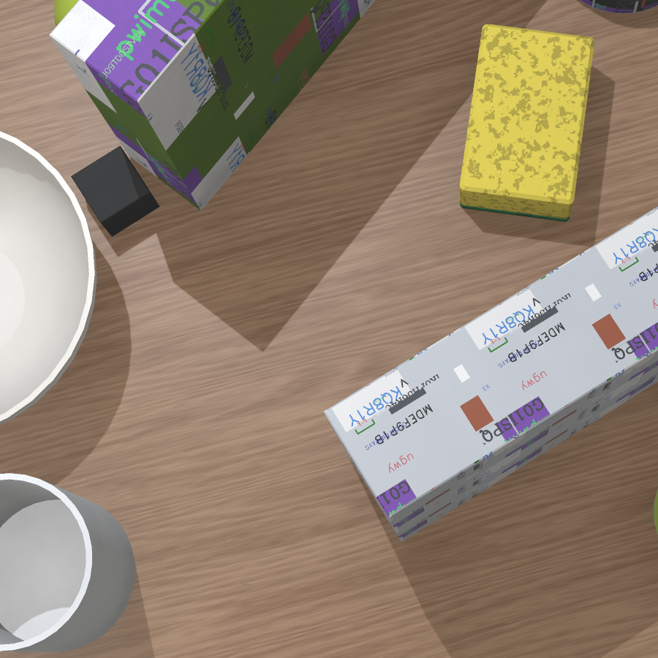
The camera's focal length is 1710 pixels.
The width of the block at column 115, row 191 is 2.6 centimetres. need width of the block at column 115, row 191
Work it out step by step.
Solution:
True size = 2.6 cm (as stated)
No estimate is needed, so the answer is 2.6 cm.
